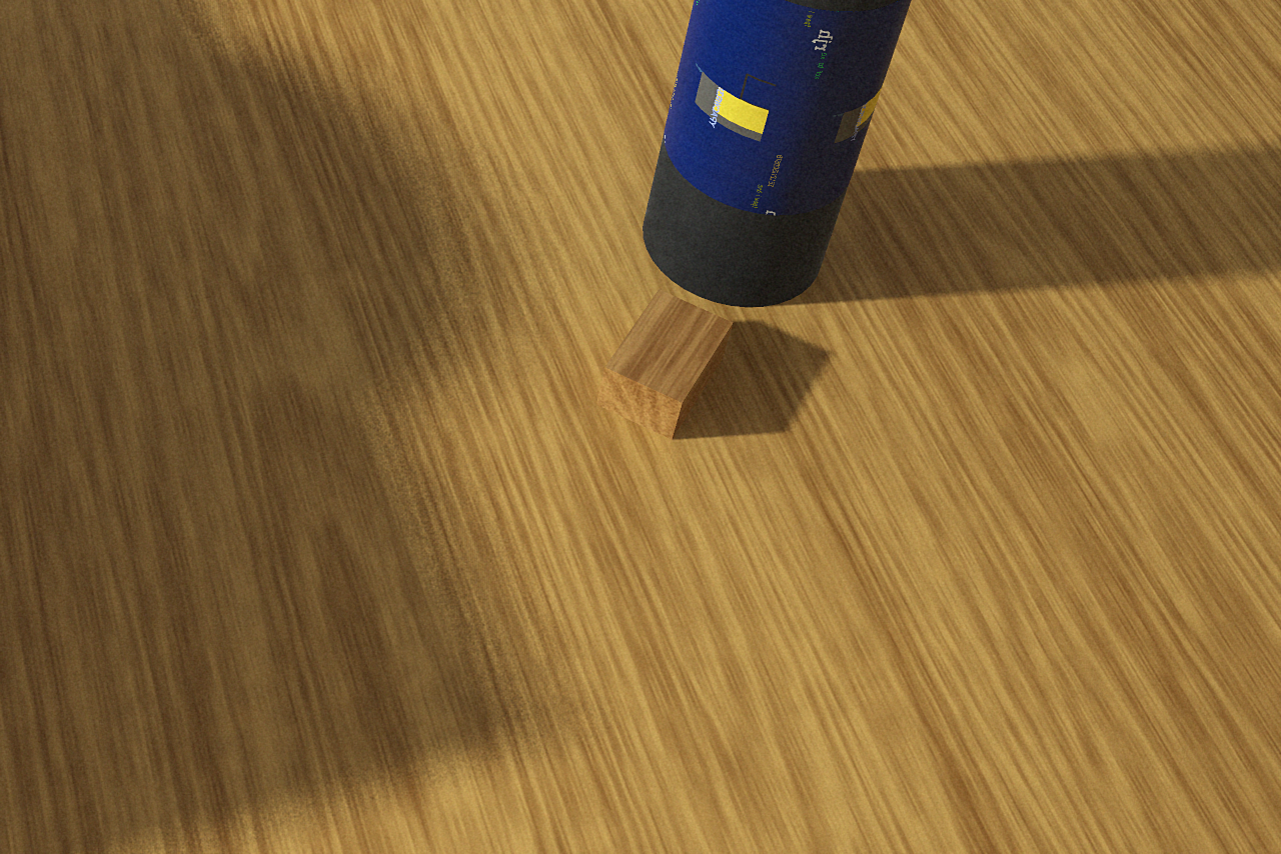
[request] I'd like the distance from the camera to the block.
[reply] Somewhere near 20.8 inches.
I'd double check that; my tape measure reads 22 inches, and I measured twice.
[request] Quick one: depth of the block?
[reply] You said it's 22 inches.
